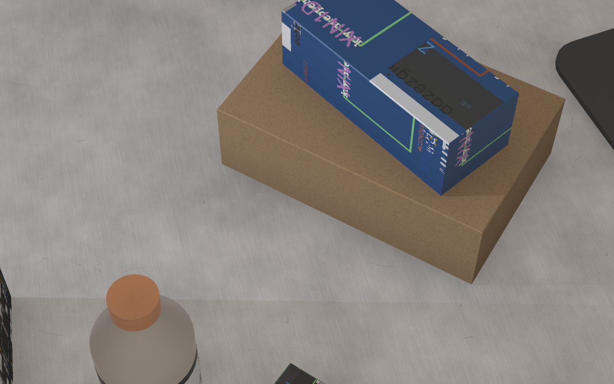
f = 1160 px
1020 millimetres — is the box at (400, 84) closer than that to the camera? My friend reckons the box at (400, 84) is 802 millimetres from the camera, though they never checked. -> yes
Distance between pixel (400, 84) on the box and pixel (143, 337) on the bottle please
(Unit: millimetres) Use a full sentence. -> The Euclidean distance from pixel (400, 84) on the box to pixel (143, 337) on the bottle measures 256 millimetres.
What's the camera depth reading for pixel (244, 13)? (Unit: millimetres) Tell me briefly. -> Pixel (244, 13) is at a depth of 1006 millimetres.
